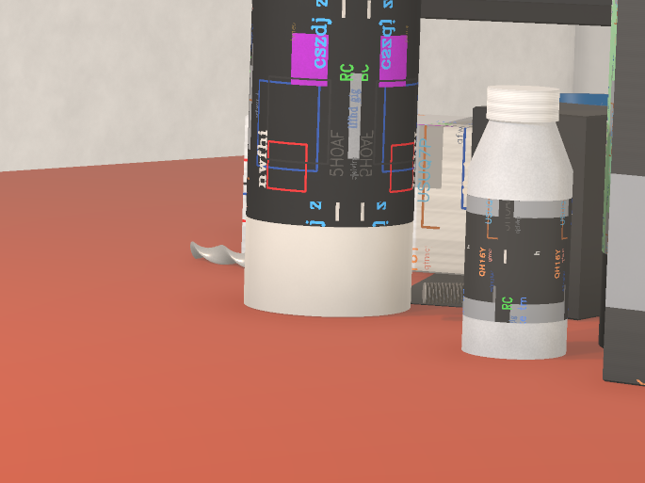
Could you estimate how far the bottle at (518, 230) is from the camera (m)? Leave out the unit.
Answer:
1.21
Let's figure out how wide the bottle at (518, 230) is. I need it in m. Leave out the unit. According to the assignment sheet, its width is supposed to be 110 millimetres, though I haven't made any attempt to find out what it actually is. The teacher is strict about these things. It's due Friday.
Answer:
0.04
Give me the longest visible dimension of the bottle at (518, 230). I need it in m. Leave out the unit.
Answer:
0.11
